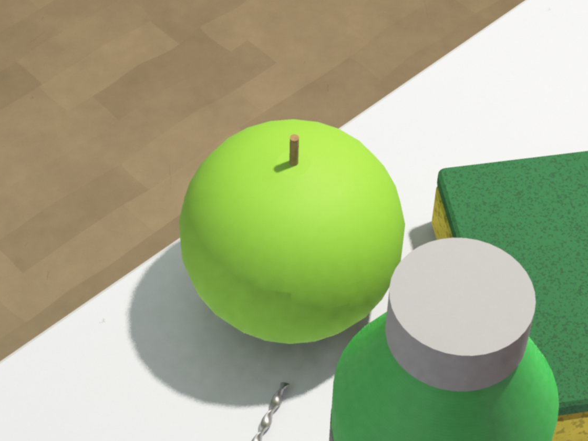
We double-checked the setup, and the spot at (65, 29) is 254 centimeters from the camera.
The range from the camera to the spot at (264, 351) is 63 centimeters.
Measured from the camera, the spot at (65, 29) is 254 centimeters away.
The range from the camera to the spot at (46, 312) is 219 centimeters.
